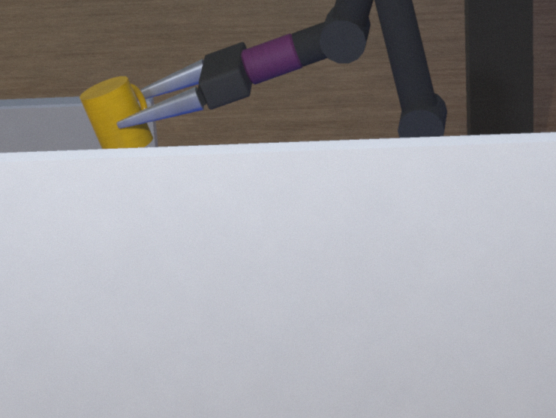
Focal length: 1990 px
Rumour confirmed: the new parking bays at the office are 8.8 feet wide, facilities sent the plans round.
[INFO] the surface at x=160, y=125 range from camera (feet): 17.1
